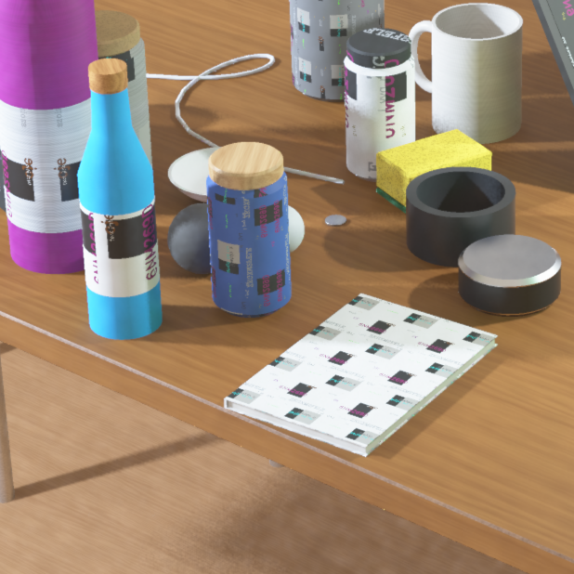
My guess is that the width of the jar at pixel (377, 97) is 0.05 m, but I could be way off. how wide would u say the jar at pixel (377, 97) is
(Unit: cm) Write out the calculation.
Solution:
Depth ~ 242.8 cm
Opposite edges: (345, 104), (414, 104)
Apparent size = 414 - 345 = 69 px
Focal length ~ 2740 px
True size = depth * apparent size / focal length = 242.8 * 69 / 2740 = 6.1 cm
